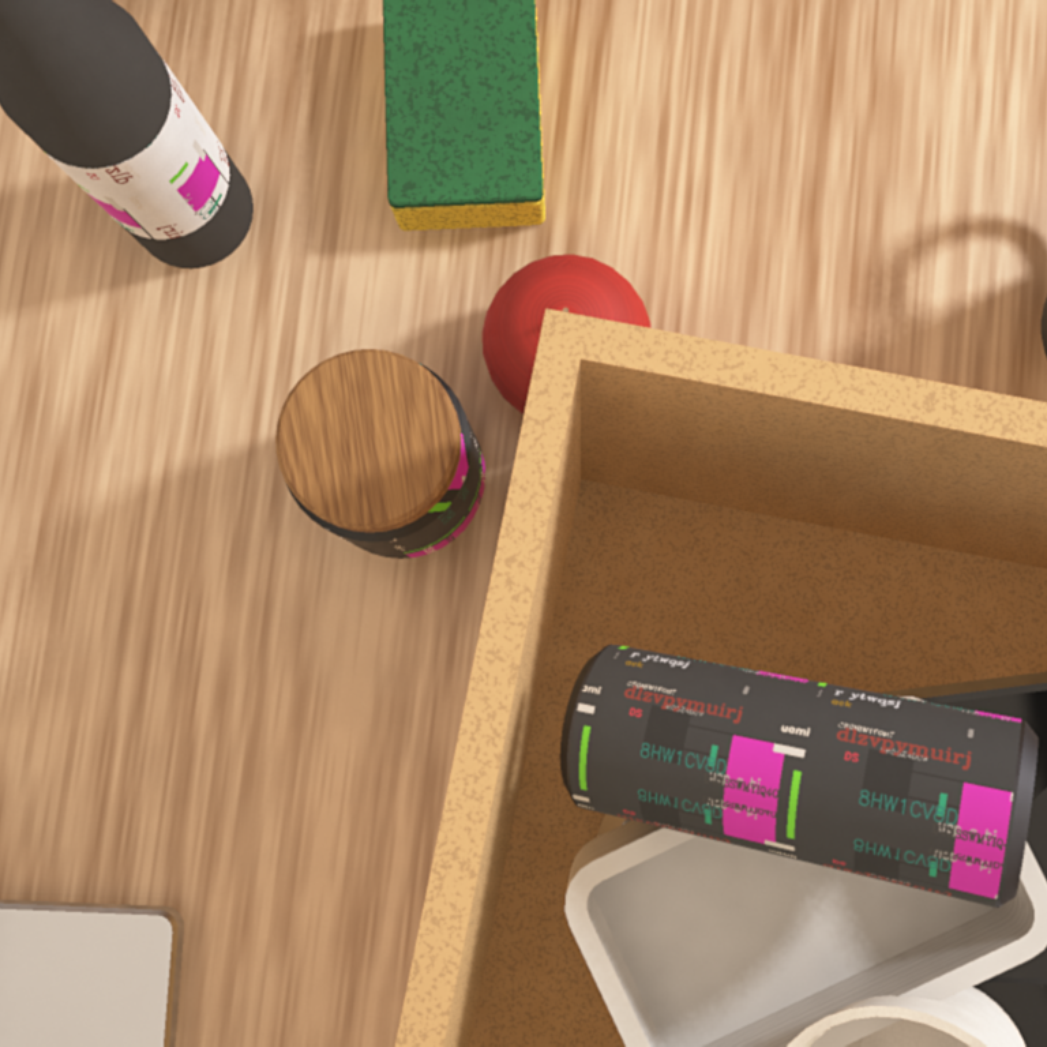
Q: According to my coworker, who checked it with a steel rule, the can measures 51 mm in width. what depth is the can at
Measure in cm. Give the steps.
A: Physical size = 5.1 cm (as stated)
Edges: (781, 855), (813, 682)
Size in the image = √((813 − 781)² + (855 − 682)²) = 176 px
Focal length ≈ 1160 px
Distance = focal length × physical size ÷ size in the image = 1160 × 5.1 ÷ 176 = 33.6 cm
